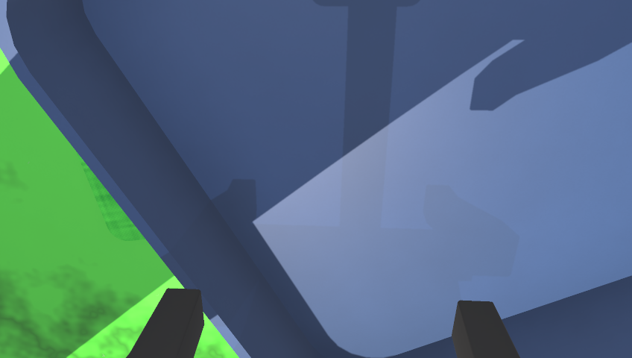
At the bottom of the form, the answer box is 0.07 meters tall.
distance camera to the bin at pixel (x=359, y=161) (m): 0.25
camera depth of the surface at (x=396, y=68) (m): 0.23
